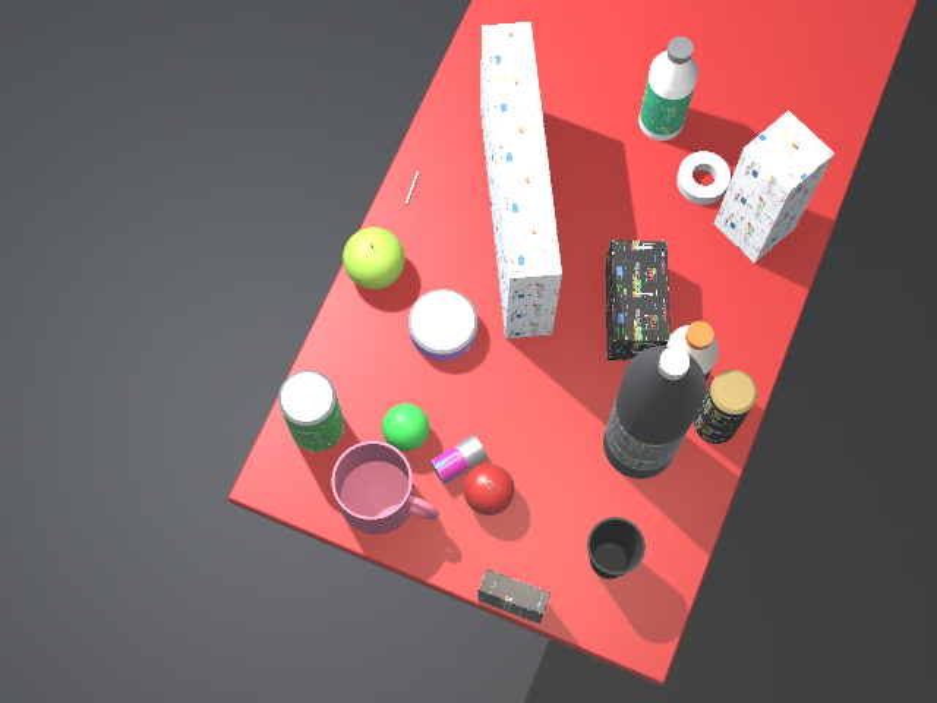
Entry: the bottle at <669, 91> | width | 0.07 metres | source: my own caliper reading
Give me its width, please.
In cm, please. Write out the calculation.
Physical span = 7.0 cm (from the question)
So the width is 7.0 cm.
